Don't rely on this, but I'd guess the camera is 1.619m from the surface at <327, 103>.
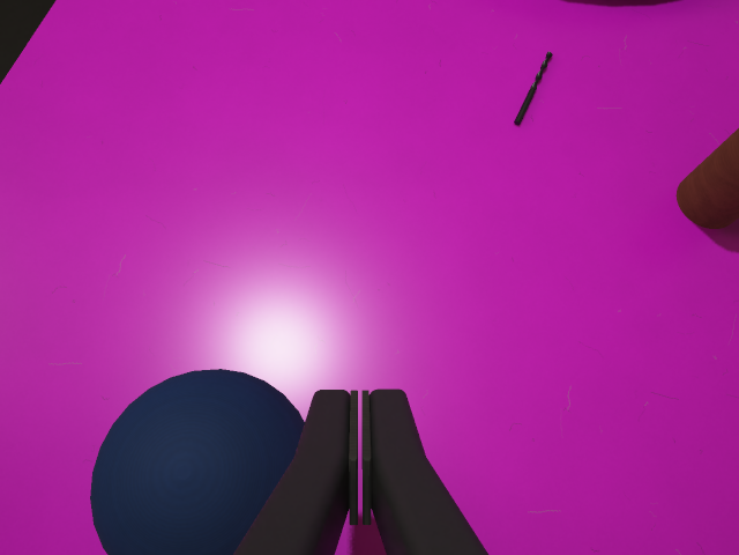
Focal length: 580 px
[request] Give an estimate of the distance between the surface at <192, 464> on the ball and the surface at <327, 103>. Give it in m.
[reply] Just about 0.182m.
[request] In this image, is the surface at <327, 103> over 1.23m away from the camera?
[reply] no
